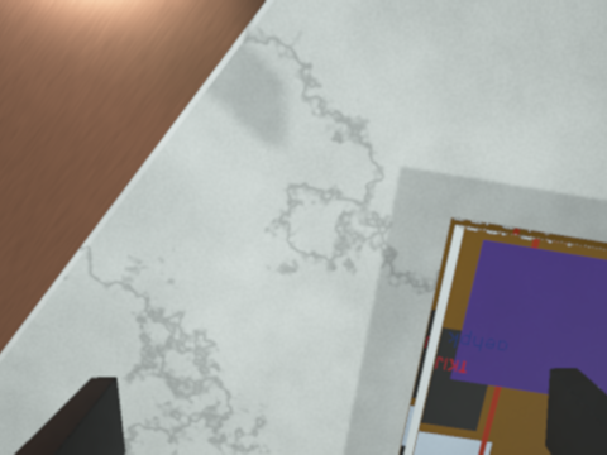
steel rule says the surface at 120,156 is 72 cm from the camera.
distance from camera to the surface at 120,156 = 72 cm
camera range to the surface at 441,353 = 11.2 cm
